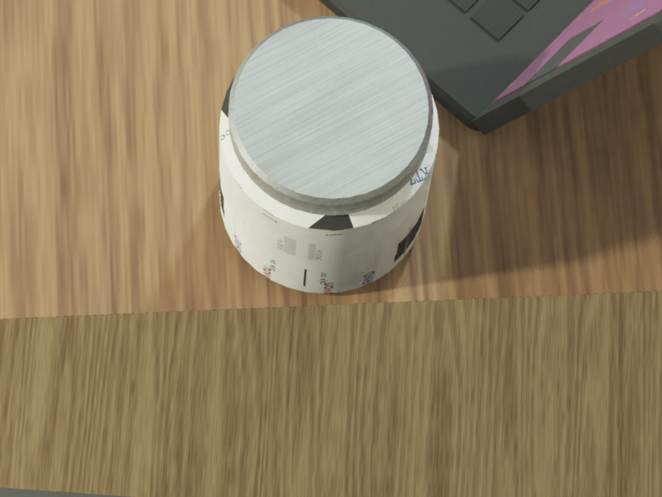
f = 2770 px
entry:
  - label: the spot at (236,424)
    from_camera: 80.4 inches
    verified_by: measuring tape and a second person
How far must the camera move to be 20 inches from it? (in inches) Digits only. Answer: 60.4
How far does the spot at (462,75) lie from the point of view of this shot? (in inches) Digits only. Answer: 46.1
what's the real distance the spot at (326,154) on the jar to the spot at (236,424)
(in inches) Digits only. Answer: 39.3
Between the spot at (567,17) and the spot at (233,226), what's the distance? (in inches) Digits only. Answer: 6.9
